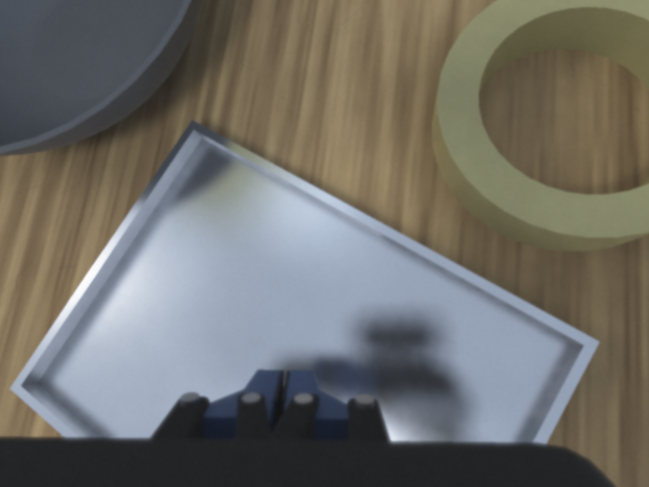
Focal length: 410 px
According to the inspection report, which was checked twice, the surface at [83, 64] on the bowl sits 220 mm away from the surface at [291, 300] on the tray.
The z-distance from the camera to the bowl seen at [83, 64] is 282 mm.
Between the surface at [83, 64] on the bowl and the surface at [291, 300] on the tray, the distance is 220 mm.
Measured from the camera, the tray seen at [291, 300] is 224 mm away.
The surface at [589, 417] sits 192 mm from the camera.
